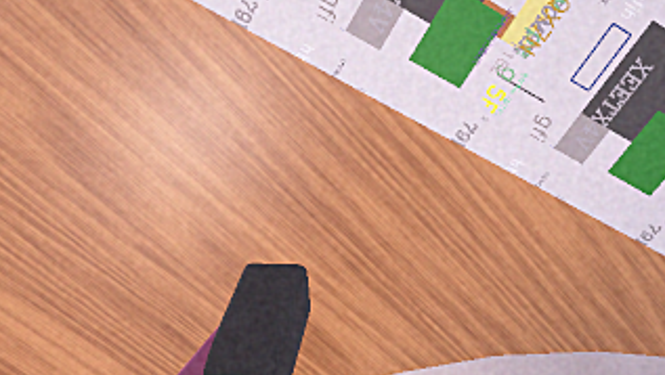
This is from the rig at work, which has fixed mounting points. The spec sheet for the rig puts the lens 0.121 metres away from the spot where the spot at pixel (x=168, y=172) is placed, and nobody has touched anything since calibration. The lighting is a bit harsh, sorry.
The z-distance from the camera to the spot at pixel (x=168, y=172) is 0.121 metres.
